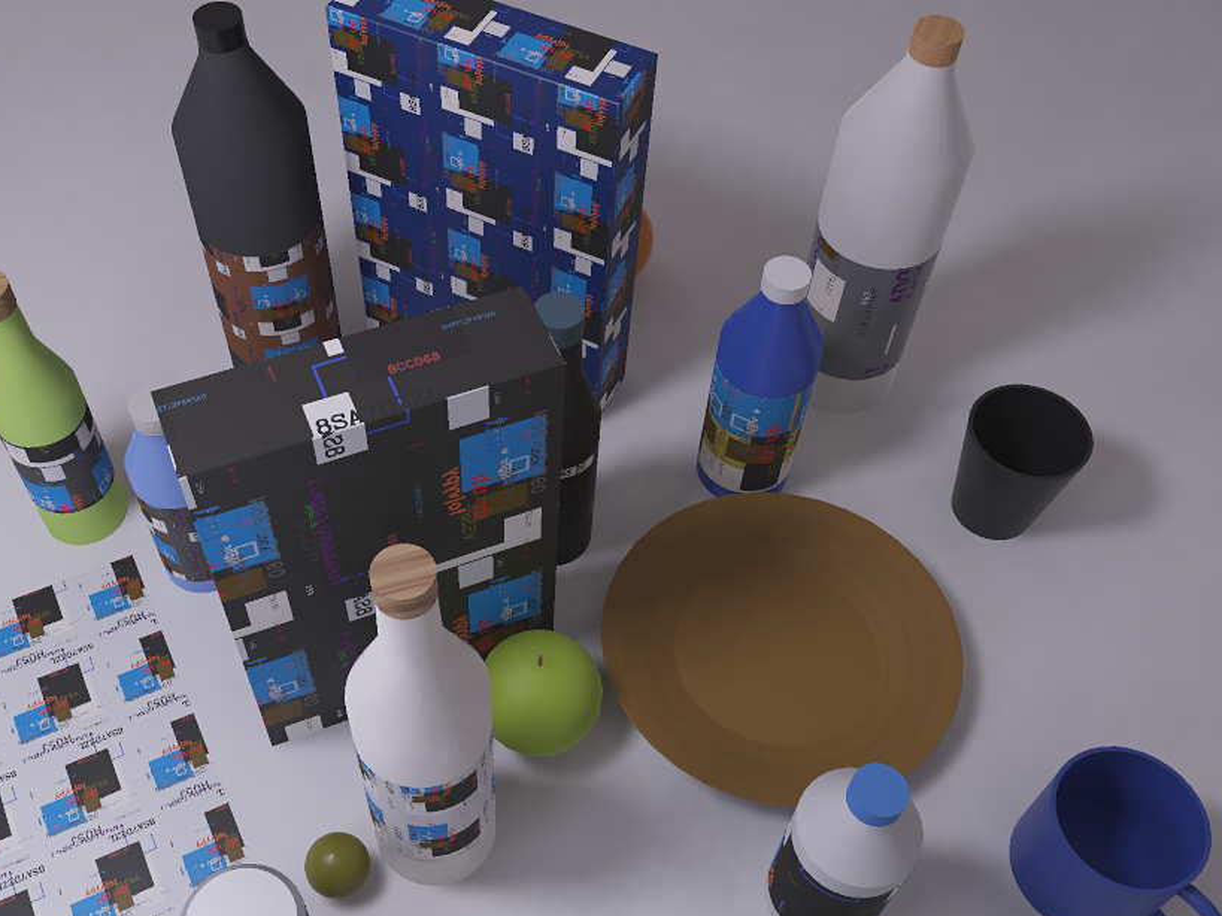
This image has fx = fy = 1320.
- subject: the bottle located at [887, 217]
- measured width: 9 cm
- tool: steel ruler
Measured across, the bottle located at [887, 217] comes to 9 cm.
